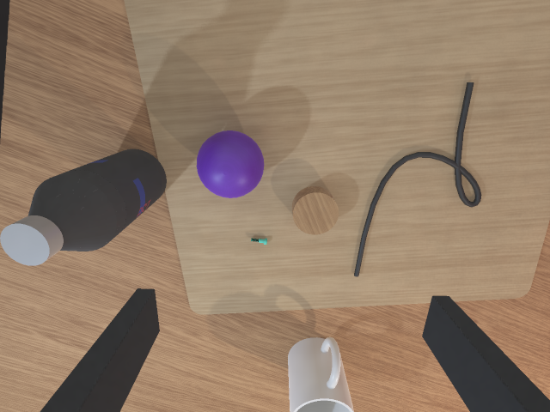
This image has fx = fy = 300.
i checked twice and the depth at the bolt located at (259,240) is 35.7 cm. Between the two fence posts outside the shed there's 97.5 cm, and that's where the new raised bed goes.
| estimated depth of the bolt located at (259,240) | 35.7 cm |
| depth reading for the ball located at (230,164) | 26.3 cm |
